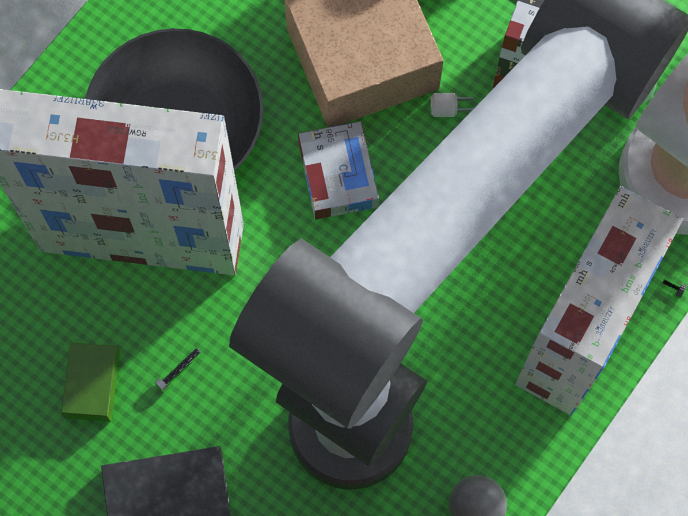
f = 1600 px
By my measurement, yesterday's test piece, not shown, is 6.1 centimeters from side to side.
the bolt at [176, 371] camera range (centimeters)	160.6
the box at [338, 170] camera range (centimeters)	165.1
